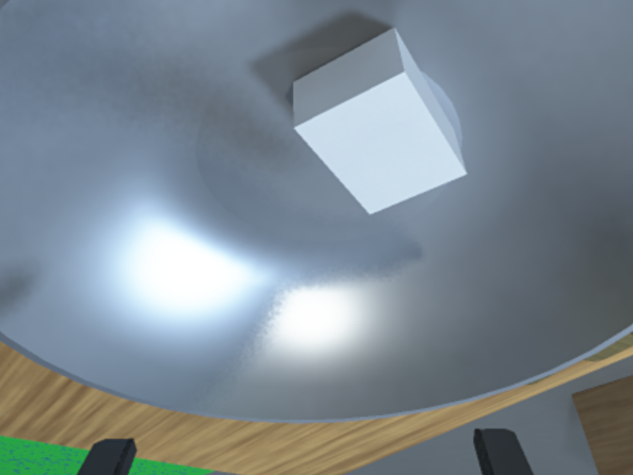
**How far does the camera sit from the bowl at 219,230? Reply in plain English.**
Maybe 17.5 centimeters.

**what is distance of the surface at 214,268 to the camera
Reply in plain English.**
I'd estimate 18.2 centimeters.

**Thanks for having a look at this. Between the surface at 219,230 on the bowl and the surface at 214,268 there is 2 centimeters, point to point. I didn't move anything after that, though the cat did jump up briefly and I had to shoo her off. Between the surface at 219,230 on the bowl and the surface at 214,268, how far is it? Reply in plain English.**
The stated value is 2 centimeters.

